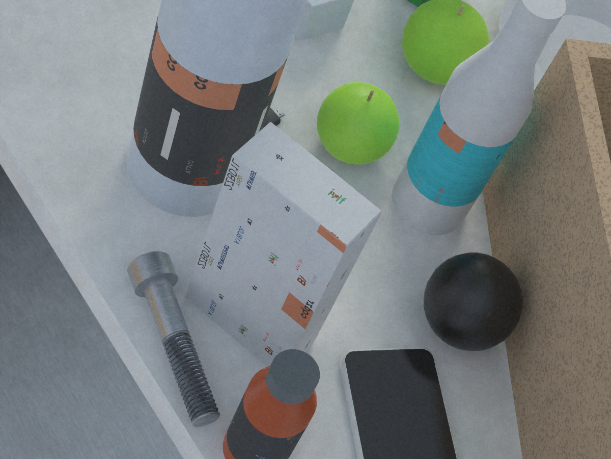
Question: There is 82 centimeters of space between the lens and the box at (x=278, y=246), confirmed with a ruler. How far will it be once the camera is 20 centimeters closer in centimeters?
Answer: 62 centimeters.

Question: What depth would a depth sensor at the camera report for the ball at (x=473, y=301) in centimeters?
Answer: 91.3 centimeters.

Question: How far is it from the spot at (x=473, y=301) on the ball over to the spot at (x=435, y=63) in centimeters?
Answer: 23 centimeters.

